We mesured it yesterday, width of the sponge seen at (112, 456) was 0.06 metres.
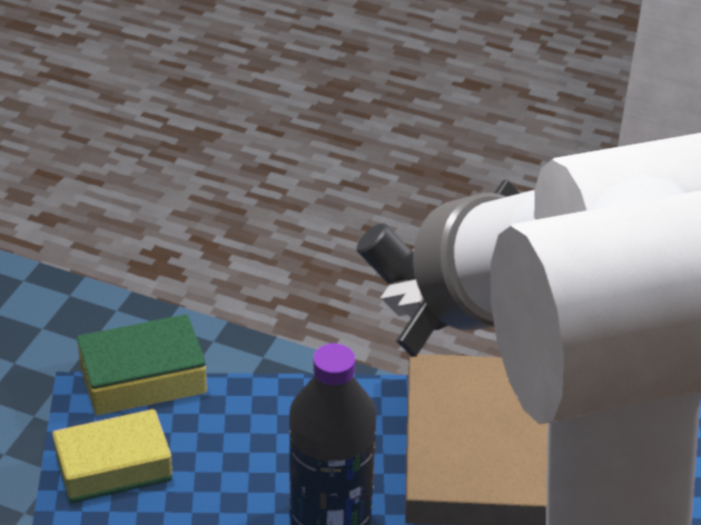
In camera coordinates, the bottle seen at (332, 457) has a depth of 1.25 metres.
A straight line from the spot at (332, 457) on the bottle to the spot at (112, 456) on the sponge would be 0.2 metres long.
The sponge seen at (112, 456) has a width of 0.06 metres.
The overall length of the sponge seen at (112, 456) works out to 0.09 metres.
